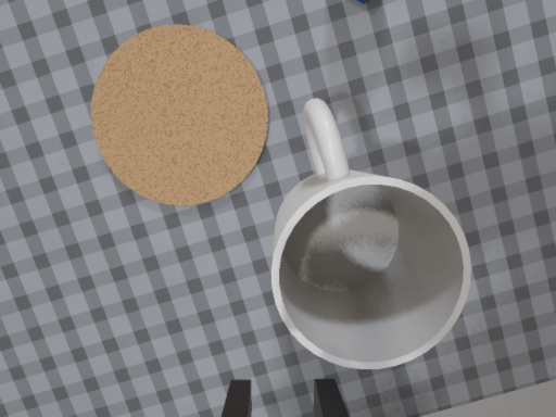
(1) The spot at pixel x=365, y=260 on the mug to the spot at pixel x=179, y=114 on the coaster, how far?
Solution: 14 cm
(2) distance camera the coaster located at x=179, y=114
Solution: 22.3 cm
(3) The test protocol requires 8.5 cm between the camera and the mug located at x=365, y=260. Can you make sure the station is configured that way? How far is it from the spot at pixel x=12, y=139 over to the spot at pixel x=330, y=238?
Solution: 19.9 cm
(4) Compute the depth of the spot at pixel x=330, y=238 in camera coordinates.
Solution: 23.2 cm
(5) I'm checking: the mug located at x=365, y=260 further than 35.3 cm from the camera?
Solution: nope
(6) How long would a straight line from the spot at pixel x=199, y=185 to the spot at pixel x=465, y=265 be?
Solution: 14.8 cm
